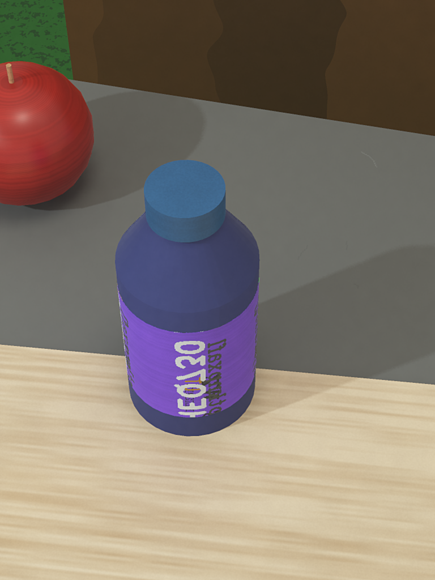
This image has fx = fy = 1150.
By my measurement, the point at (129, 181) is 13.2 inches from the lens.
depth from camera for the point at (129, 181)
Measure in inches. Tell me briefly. It's 13.2 inches away.
